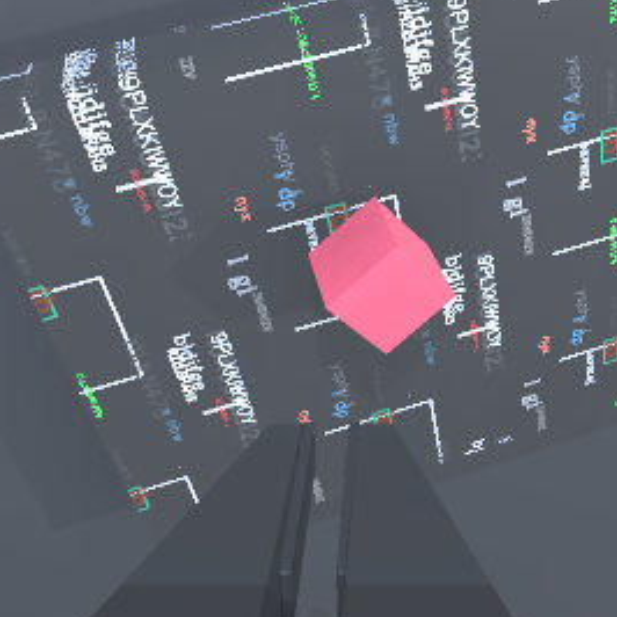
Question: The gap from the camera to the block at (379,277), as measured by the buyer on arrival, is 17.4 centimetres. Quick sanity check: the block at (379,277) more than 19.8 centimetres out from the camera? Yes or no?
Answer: no

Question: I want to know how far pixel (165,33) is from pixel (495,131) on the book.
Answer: 7.2 centimetres

